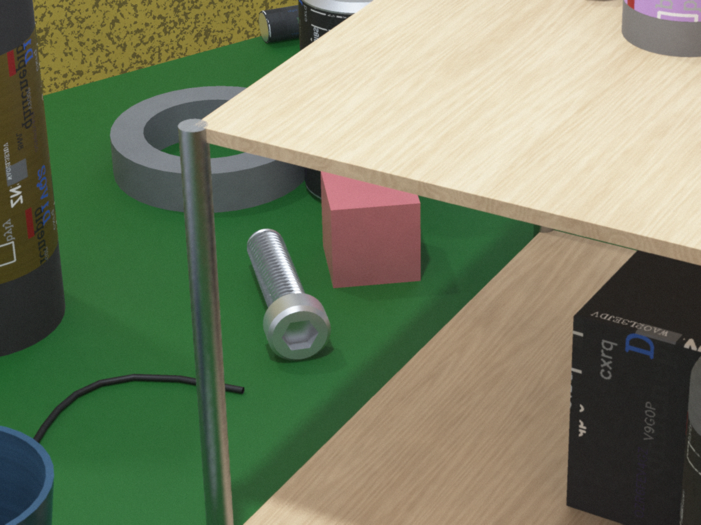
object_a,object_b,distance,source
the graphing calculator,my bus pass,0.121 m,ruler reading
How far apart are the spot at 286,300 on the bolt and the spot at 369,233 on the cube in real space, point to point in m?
0.076

